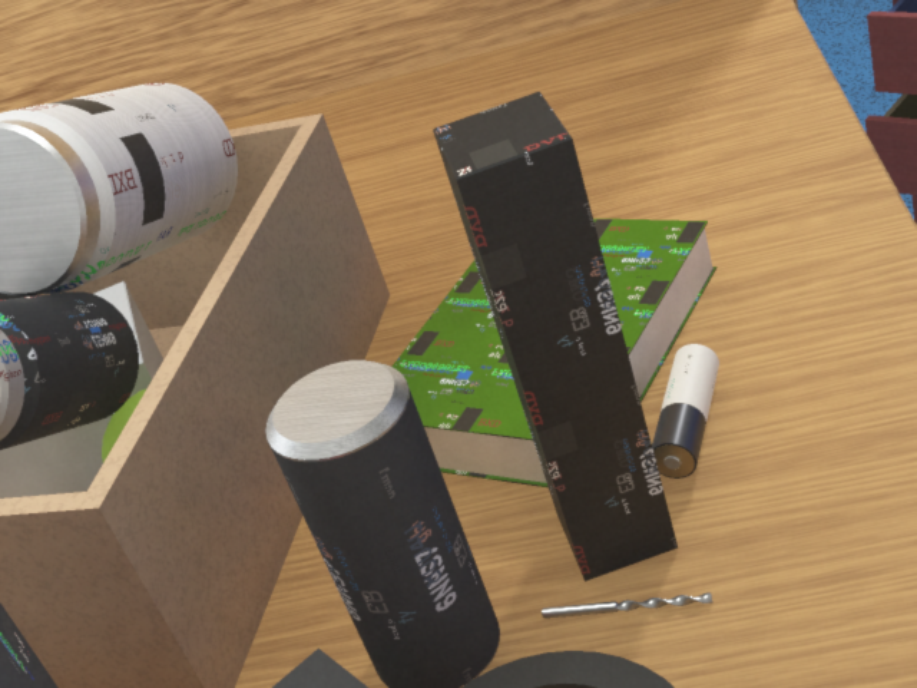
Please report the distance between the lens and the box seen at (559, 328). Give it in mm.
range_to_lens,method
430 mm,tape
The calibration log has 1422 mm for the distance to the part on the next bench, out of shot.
430 mm
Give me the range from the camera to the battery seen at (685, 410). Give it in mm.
525 mm
